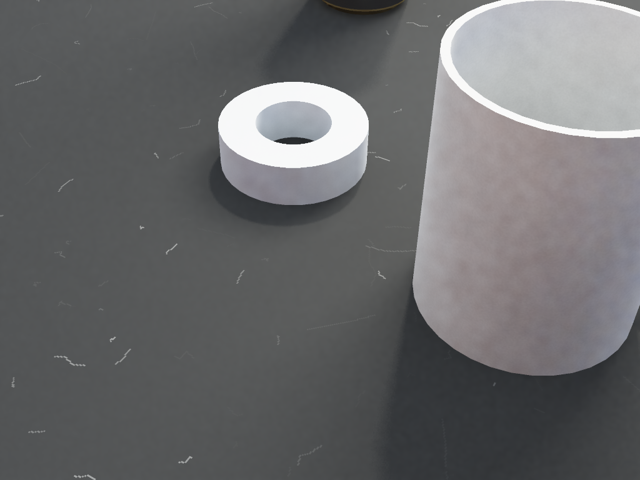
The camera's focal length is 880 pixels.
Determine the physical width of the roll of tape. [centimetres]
6cm
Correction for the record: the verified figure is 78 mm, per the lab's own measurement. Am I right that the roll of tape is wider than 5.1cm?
Yep
